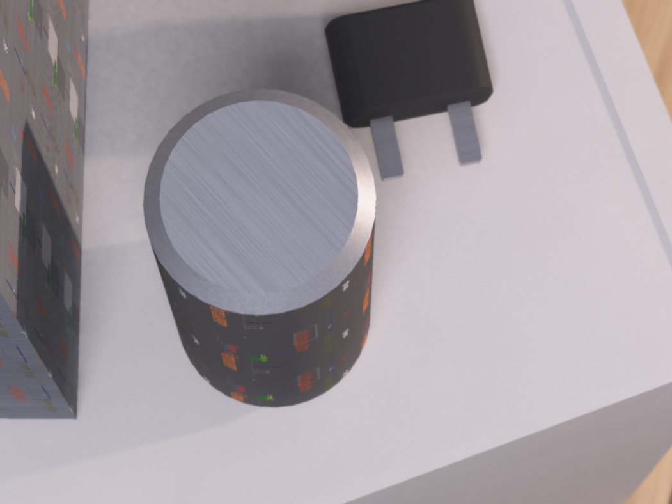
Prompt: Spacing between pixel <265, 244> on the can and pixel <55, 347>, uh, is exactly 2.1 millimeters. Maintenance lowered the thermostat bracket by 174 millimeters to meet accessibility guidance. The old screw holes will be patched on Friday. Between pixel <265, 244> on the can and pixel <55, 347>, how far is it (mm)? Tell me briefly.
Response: That 2.1 millimeters doesn't fit this picture. I'd estimate 93 millimeters.

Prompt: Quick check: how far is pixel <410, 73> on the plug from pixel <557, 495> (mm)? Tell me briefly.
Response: Around 227 millimeters.

